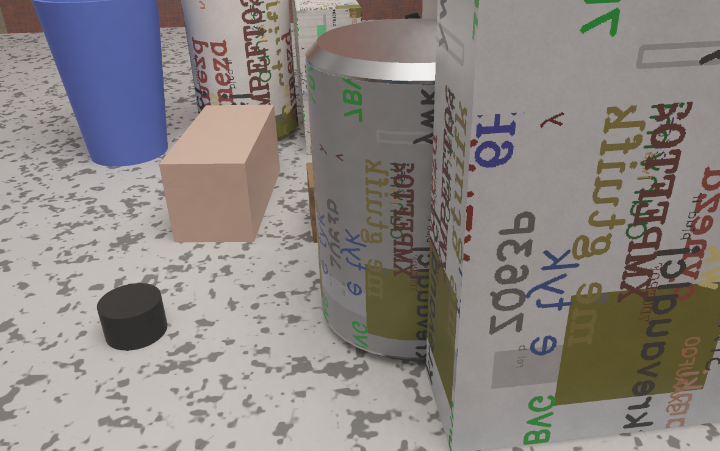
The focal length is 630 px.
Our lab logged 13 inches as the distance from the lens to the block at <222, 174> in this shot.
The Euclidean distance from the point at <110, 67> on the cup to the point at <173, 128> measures 4.3 inches.
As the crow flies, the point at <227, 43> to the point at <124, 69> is 2.8 inches.
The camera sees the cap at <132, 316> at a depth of 10.4 inches.
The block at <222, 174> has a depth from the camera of 13 inches.
